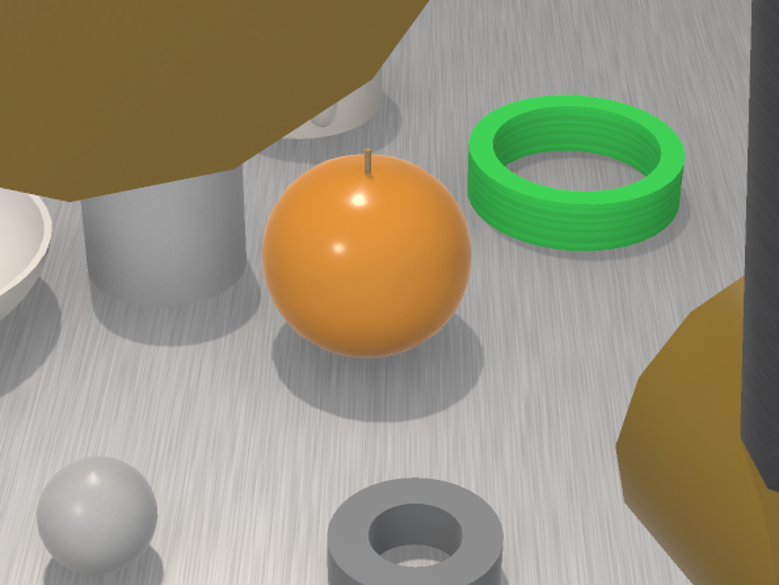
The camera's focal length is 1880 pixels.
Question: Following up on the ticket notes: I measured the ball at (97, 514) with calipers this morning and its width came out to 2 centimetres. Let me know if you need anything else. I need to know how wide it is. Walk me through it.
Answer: True span ≈ 2.0 cm (given)
No estimate is needed, so the answer is 2.0 cm.
